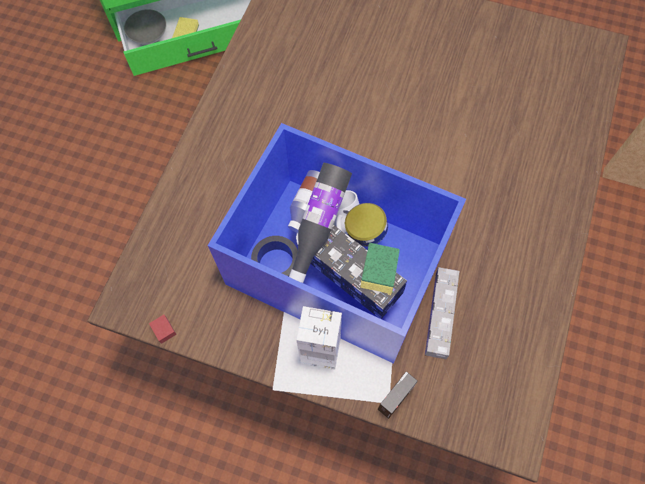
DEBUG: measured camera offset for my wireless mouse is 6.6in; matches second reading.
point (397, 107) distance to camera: 61.5in.
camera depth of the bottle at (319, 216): 47.1in.
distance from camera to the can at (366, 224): 49.5in.
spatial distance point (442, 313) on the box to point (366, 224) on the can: 9.9in.
